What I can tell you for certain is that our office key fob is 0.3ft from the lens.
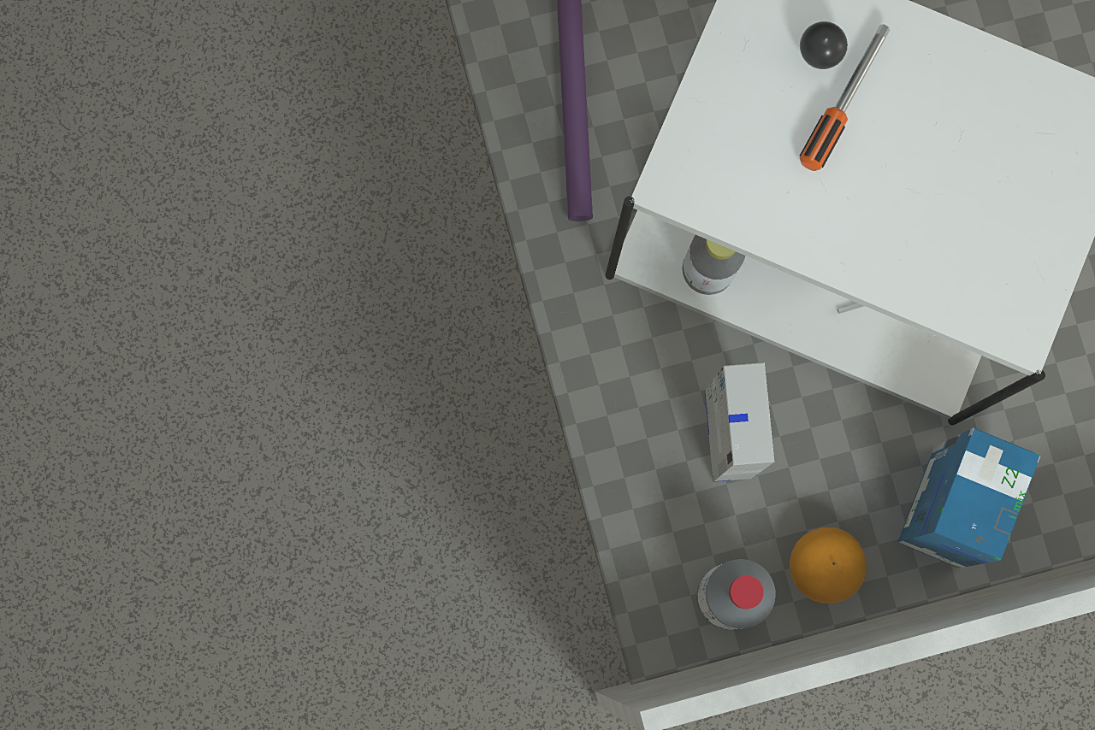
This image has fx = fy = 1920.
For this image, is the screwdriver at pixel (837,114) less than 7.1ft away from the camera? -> Yep
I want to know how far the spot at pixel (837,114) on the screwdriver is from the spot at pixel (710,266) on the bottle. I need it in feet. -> 0.8
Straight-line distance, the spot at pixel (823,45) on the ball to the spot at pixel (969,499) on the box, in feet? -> 1.4
